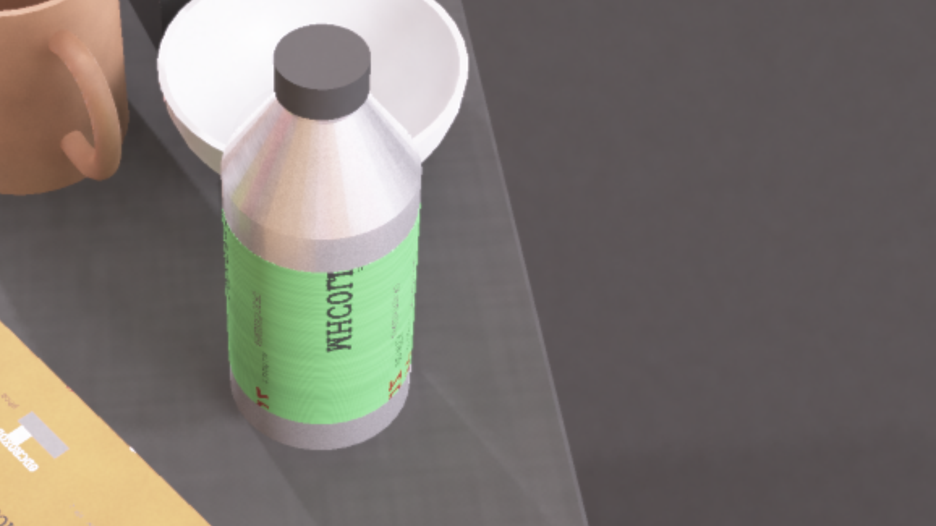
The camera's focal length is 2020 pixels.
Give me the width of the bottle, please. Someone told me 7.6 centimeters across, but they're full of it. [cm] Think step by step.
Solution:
Depth ≈ 65.5 cm
Opposite edges: (224, 237), (416, 237)
Apparent size = 416 - 224 = 192 px
Actual size = depth · apparent size / focal length = 65.5 · 192 / 2020 = 6.2 cm
